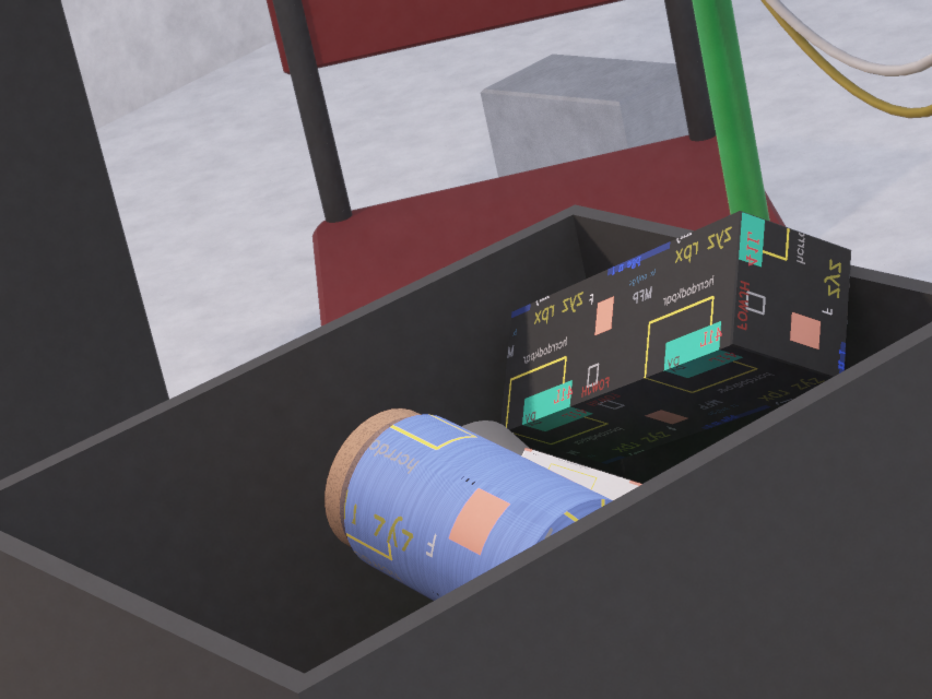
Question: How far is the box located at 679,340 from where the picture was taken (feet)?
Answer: 4.3 feet.

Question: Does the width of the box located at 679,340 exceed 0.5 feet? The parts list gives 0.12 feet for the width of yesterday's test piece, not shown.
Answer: No.

